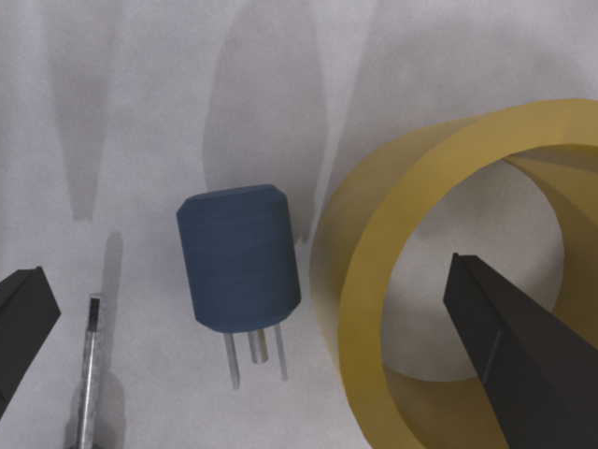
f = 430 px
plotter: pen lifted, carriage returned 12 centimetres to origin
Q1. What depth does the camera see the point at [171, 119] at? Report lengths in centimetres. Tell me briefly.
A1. The point at [171, 119] is at a depth of 12.4 centimetres.

